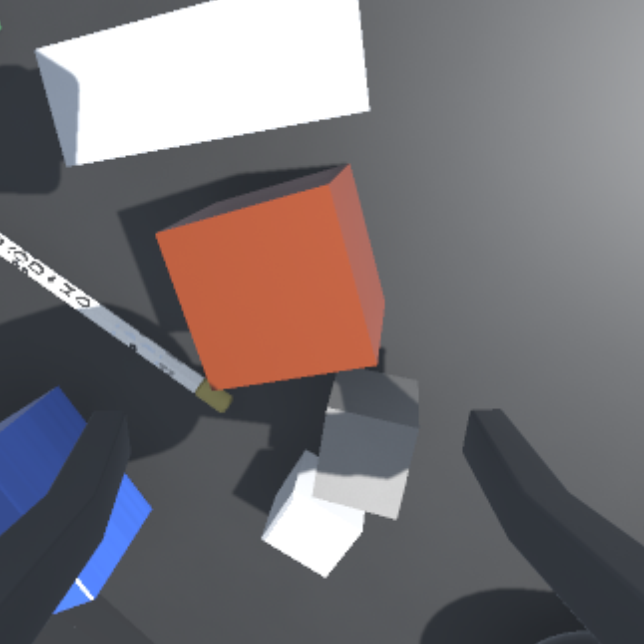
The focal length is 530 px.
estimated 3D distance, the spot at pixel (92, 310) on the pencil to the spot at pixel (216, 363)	8 cm
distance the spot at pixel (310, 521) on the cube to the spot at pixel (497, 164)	13 cm
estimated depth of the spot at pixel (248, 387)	20 cm
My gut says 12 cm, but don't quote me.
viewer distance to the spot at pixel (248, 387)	20 cm
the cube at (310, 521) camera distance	19 cm
